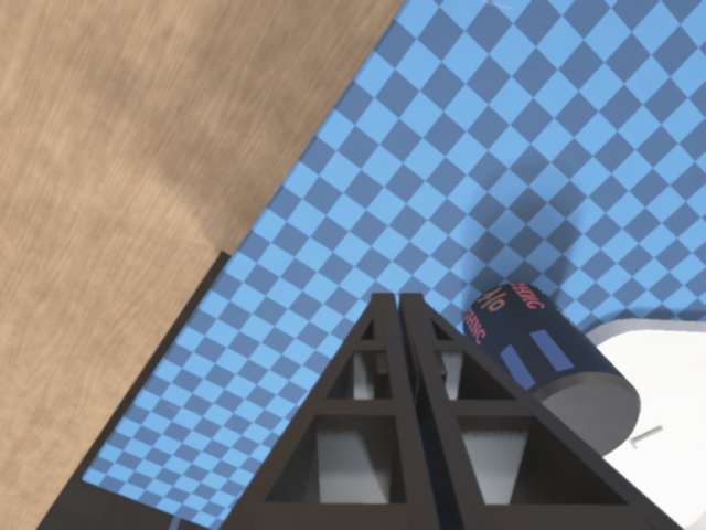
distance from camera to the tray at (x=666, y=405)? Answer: about 369mm
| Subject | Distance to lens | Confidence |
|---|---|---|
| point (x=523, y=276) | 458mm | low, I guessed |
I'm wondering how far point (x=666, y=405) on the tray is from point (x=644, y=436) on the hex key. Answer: about 38mm
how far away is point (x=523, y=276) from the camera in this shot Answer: about 308mm
